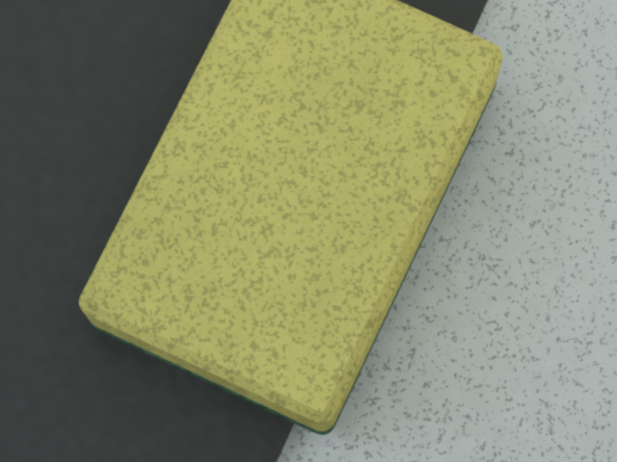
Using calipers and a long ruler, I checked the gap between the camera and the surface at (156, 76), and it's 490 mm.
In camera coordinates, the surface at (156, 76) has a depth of 490 mm.
